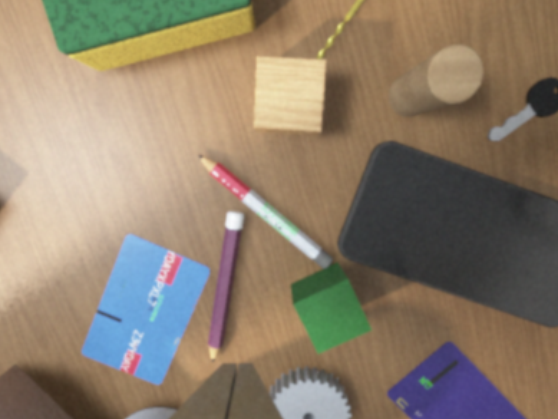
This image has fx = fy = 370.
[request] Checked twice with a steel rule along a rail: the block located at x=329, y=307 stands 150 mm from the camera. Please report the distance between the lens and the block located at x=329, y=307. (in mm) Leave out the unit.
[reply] 150
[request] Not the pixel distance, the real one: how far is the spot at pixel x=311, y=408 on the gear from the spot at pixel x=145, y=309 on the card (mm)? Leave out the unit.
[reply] 93
